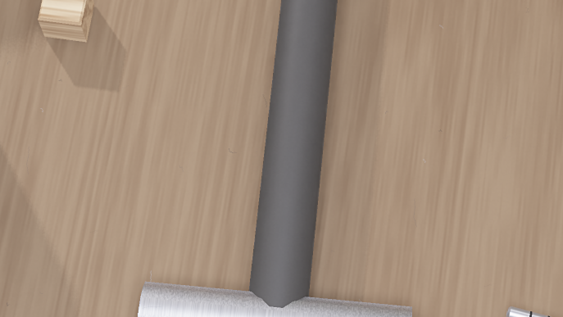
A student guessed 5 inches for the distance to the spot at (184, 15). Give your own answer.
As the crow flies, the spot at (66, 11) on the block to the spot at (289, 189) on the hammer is 5.1 inches.
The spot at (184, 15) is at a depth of 25.1 inches.
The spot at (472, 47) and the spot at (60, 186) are 7.6 inches apart.
